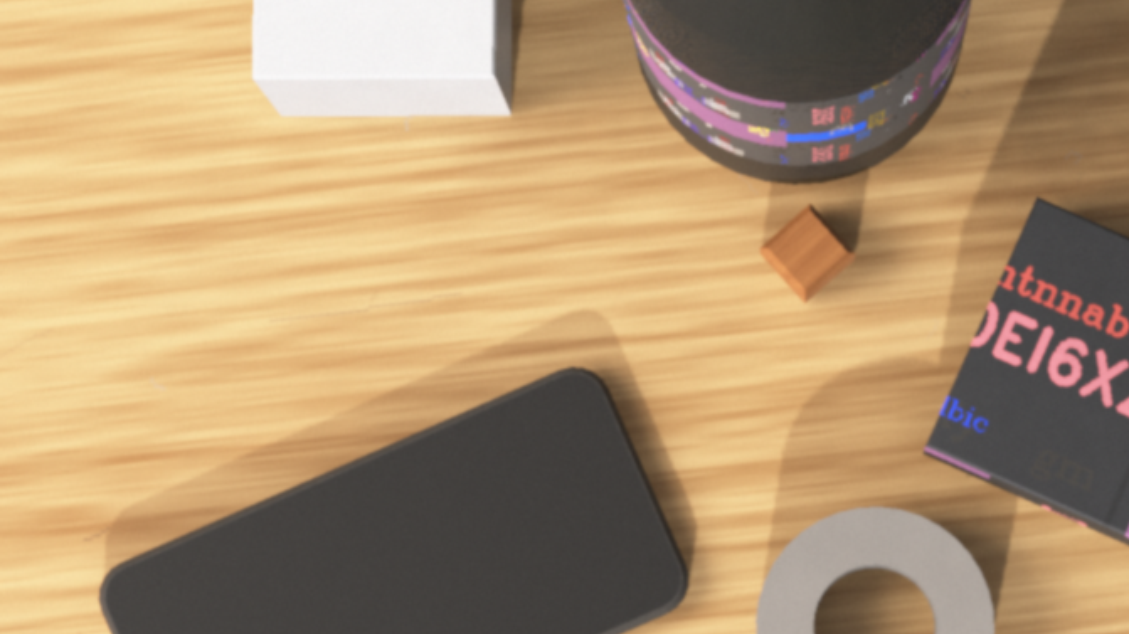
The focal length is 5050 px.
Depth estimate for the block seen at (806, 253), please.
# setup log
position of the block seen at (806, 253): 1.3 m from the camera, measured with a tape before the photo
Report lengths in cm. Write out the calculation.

Distance from the camera = 130.0 cm (given)
There's nothing to calculate: the depth is 130.0 cm.
